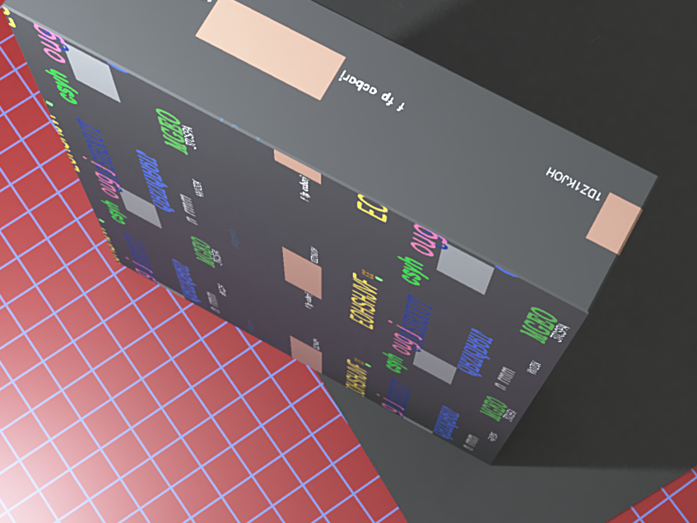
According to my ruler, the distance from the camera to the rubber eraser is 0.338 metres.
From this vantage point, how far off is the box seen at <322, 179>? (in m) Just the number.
0.494

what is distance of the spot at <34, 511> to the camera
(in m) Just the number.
0.752

